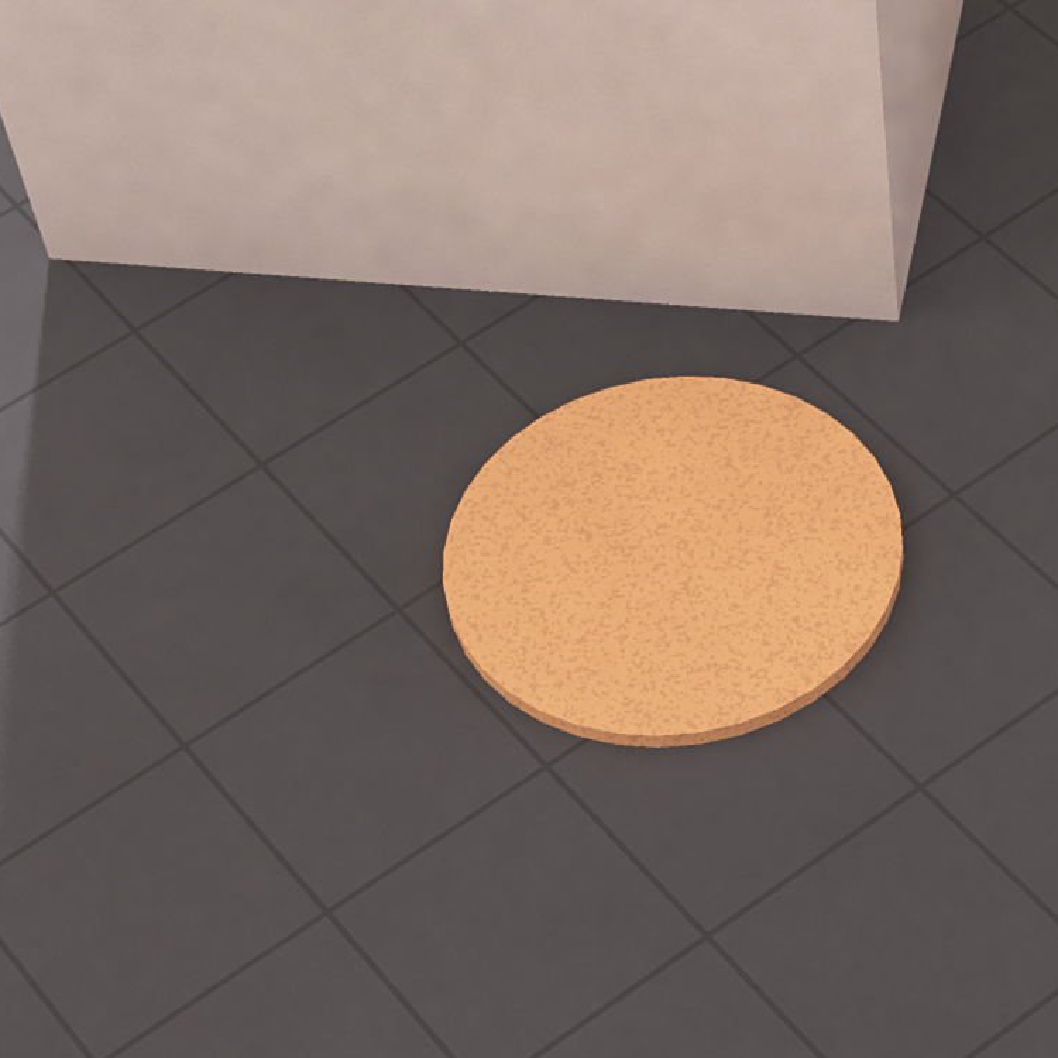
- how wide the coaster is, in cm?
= 9.7
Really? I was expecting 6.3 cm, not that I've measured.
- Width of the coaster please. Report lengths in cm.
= 9.7
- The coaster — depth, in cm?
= 74.2
